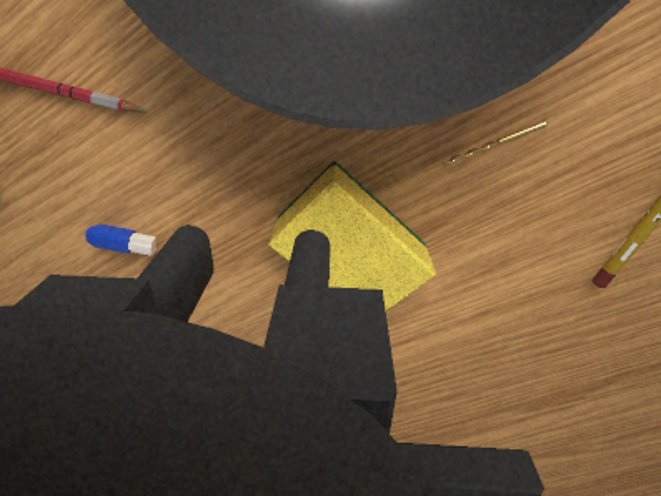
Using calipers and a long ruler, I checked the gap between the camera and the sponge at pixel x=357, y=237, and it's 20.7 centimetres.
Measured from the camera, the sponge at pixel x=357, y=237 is 20.7 centimetres away.
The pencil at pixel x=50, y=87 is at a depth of 19.4 centimetres.
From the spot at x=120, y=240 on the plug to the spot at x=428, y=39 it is 21.9 centimetres.
